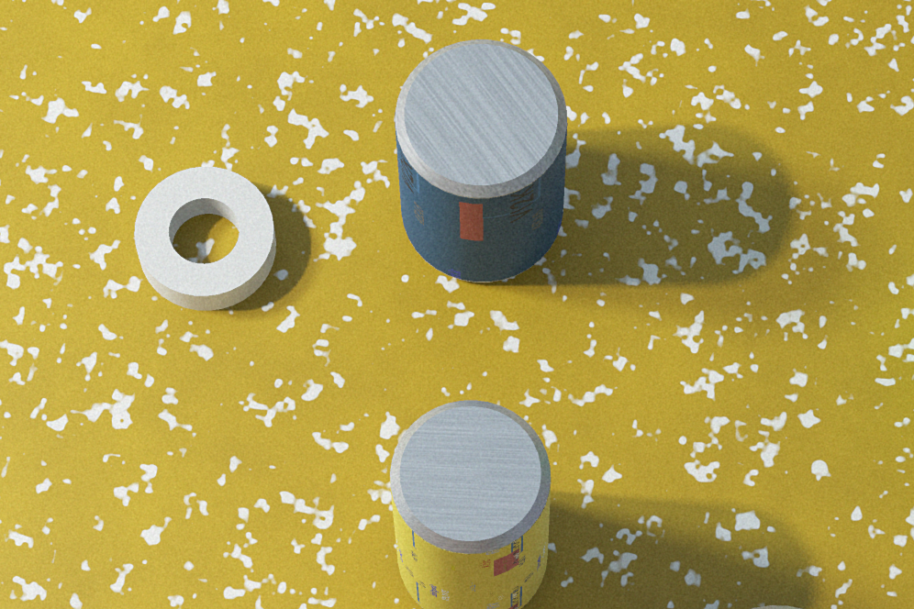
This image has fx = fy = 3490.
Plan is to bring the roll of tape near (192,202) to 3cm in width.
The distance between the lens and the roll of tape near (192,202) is 158cm.
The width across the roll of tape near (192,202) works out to 6cm.
